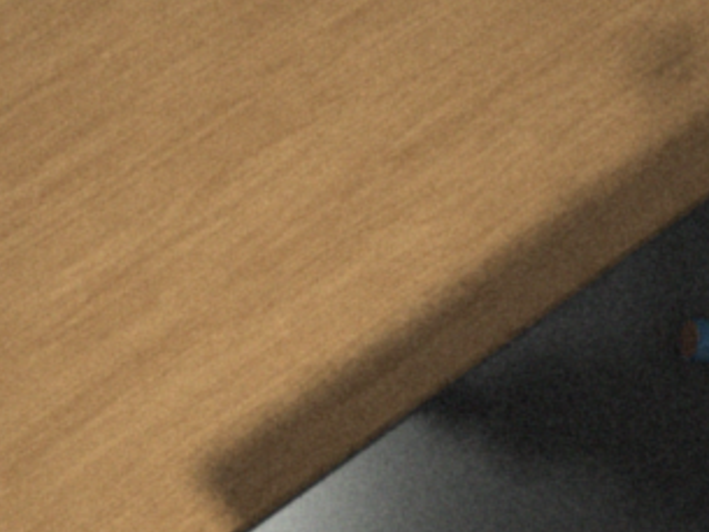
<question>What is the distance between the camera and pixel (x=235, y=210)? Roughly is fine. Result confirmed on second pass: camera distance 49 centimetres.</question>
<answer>49 centimetres</answer>
